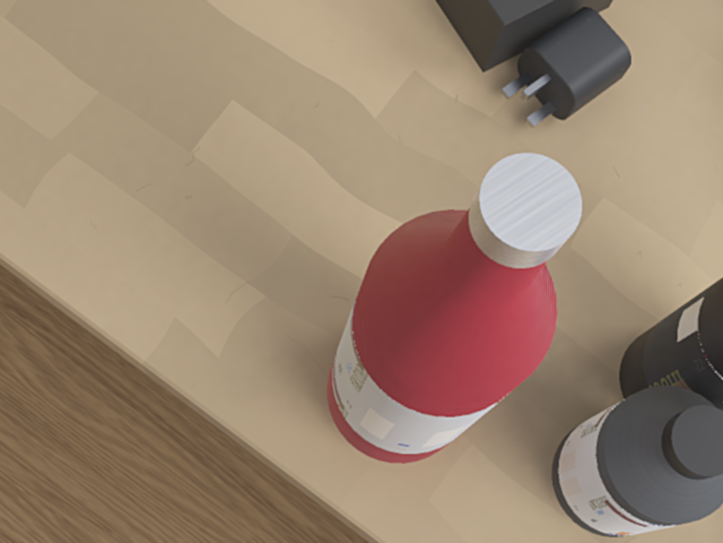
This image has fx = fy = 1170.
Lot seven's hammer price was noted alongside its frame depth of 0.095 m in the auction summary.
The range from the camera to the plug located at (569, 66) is 0.647 m.
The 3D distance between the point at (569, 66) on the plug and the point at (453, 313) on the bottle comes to 0.29 m.
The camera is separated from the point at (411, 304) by 0.414 m.
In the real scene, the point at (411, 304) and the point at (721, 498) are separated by 0.202 m, point to point.
